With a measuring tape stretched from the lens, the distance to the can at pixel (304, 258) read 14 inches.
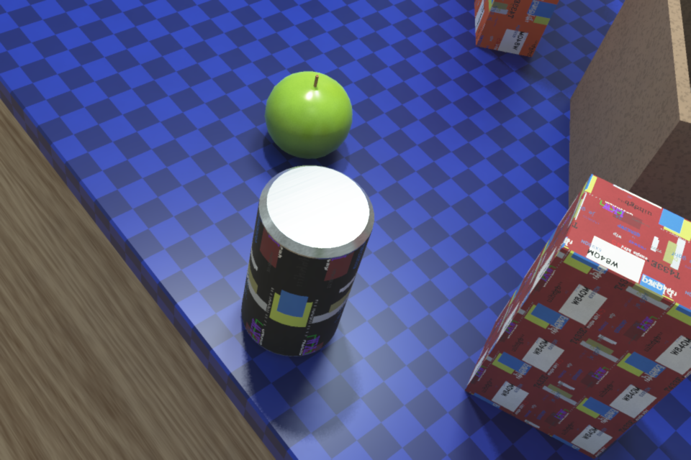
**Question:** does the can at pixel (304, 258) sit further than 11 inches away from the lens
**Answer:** yes

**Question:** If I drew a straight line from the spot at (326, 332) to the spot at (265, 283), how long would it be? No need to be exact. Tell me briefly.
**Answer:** As the crow flies, the spot at (326, 332) to the spot at (265, 283) is 2 inches.

